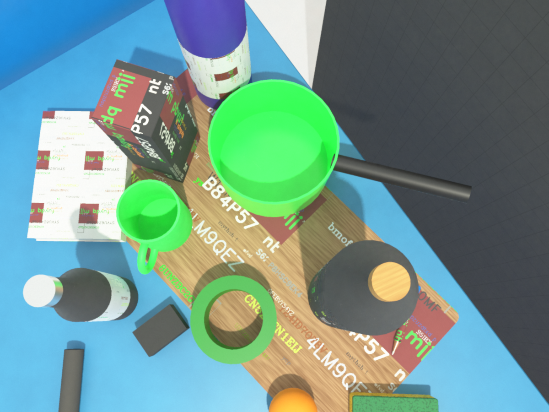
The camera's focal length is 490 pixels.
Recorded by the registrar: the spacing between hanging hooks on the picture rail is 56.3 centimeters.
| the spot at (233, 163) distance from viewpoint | 72 centimeters |
